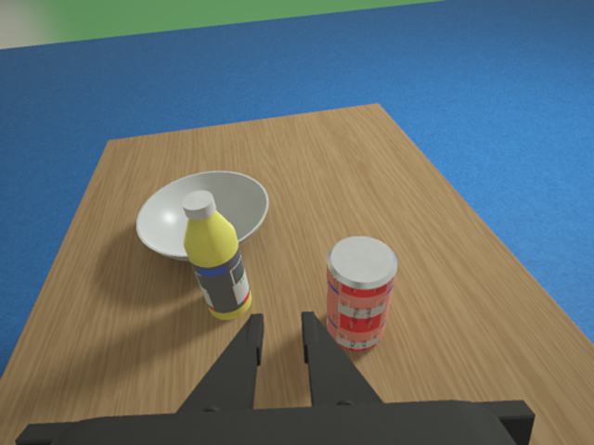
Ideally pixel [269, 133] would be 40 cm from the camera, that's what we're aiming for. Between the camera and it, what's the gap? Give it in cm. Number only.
76.9
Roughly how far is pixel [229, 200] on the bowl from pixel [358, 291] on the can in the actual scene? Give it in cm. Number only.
32.8
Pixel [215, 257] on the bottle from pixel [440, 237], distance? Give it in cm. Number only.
33.1
